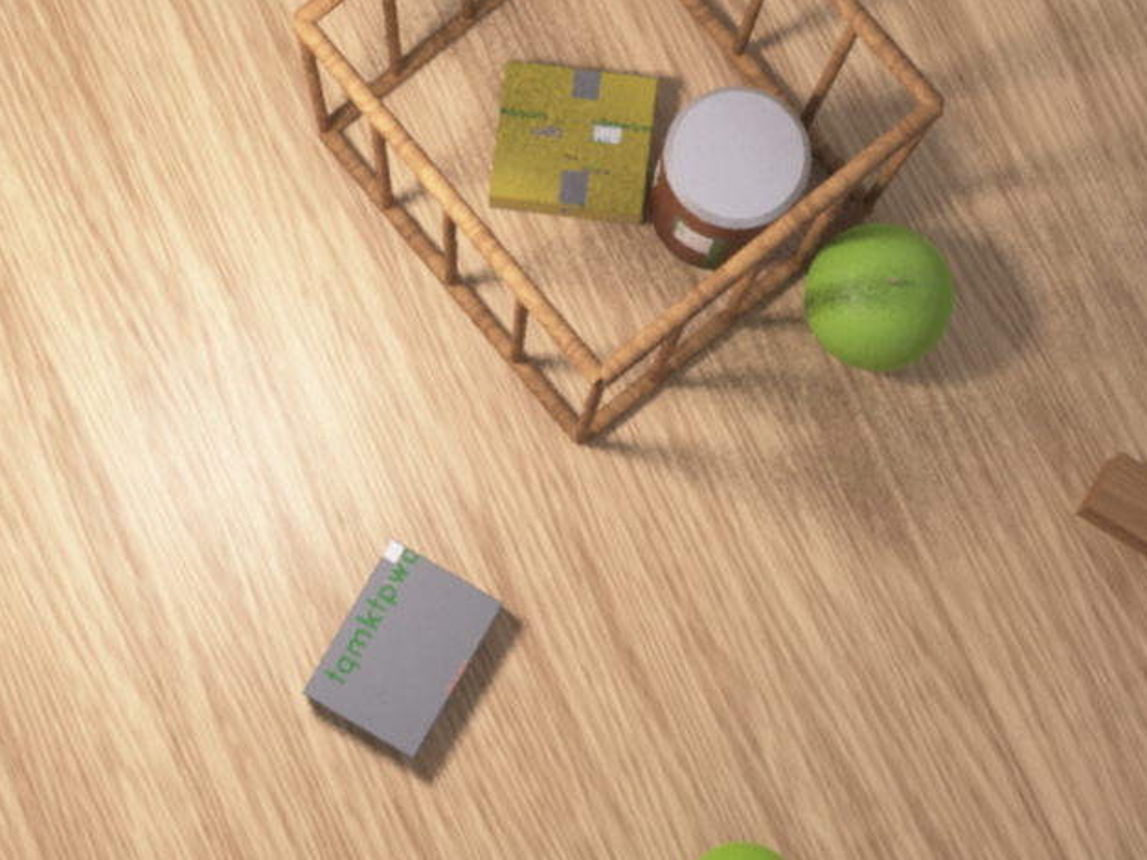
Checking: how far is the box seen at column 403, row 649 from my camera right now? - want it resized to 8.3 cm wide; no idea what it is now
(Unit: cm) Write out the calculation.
True span ≈ 6.6 cm
Opposite edges: (348, 616), (458, 680)
Span in the image = √((458 − 348)² + (680 − 616)²) = 127 px
Focal length ≈ 2370 px
Depth = focal length × true span ÷ span in the image = 2370 × 6.6 ÷ 127 = 123.2 cm
